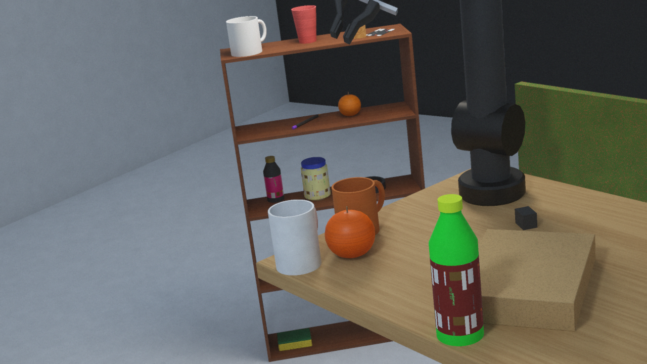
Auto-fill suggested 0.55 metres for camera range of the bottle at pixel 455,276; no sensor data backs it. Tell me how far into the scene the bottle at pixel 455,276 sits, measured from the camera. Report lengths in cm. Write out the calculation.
Real span ~ 19.6 cm
Endpoints: (449, 194), (460, 346)
Span in the image = sqrt((460 - 449)**2 + (346 - 194)**2) = 152 px
Focal length ~ 940 px
Depth = focal length * real span / span in the image = 940 * 19.6 / 152 = 121.2 cm
